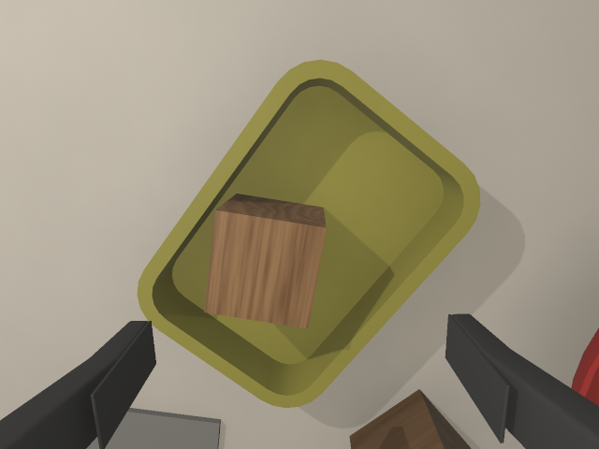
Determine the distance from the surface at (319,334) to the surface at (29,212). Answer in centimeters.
16.6 cm
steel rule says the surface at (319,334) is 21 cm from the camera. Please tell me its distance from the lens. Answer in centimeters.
21 cm
